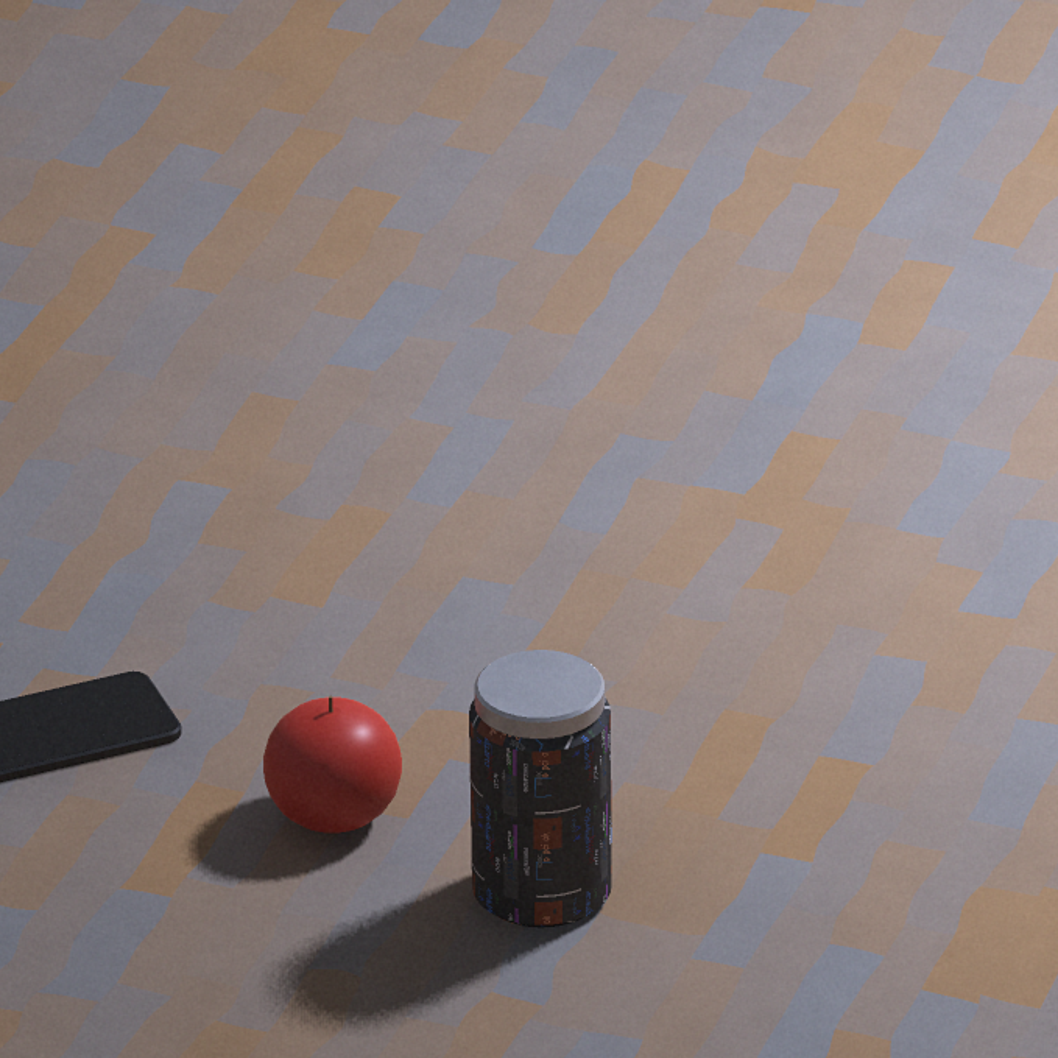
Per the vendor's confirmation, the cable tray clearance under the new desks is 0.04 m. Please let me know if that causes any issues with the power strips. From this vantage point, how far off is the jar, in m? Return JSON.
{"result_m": 4.78}

